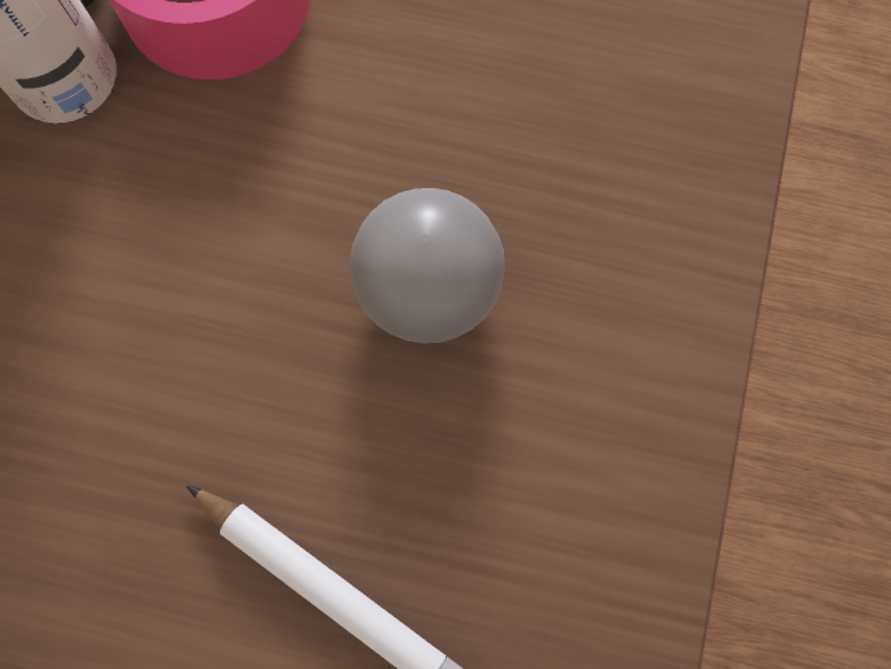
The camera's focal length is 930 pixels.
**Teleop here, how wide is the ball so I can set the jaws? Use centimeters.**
6.4cm.

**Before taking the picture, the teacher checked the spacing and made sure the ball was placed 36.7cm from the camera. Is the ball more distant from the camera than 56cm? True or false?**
False.

